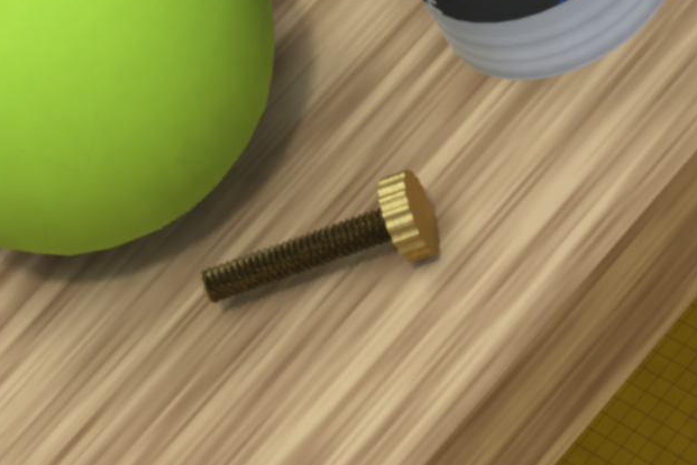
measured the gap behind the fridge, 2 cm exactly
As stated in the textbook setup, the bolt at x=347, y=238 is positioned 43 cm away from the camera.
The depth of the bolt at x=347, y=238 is 43 cm.
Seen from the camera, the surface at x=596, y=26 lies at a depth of 44 cm.
